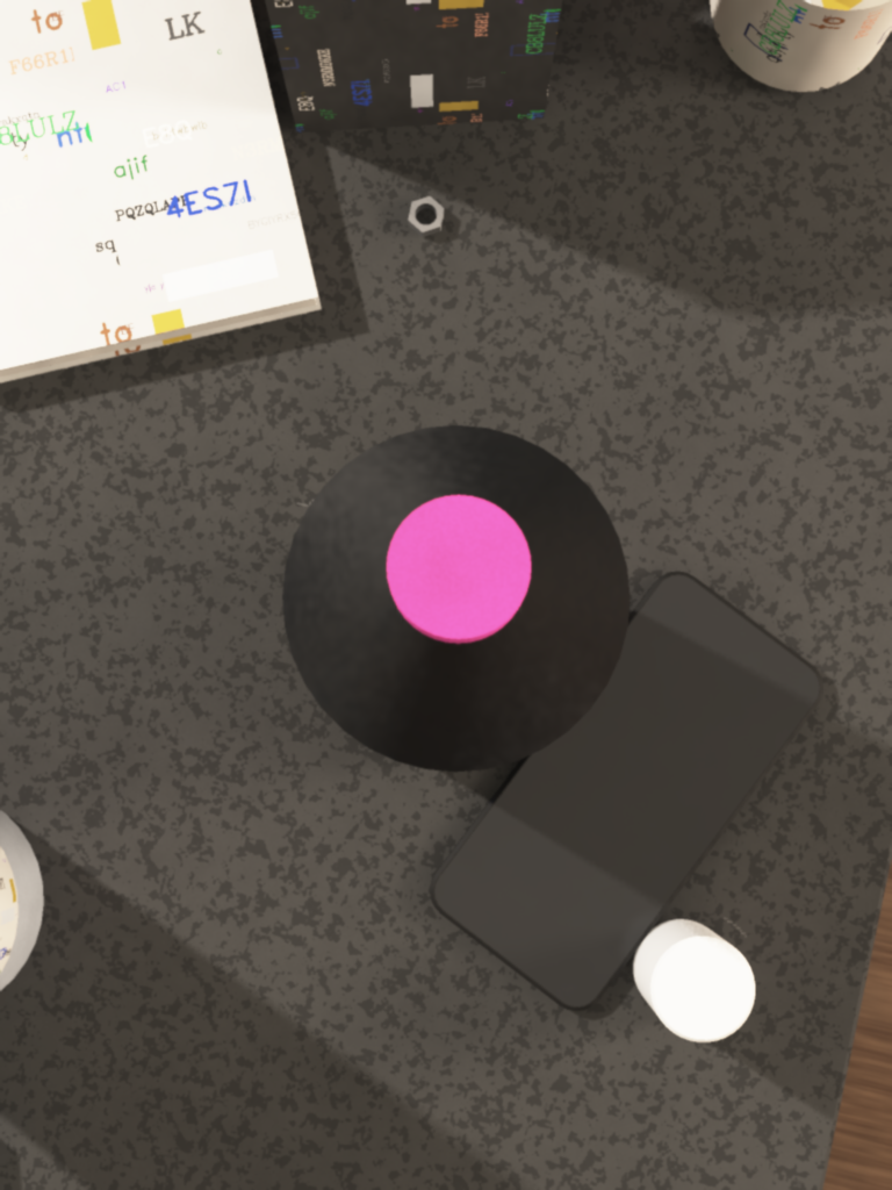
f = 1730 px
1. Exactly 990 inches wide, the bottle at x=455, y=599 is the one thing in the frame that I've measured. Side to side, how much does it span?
It looks closer to 3.4 inches, so I'd double-check that 990 inches.
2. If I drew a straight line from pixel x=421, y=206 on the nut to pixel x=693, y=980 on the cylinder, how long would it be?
roughly 12.3 inches
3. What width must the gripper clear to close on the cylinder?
Looks like 1.4 inches.
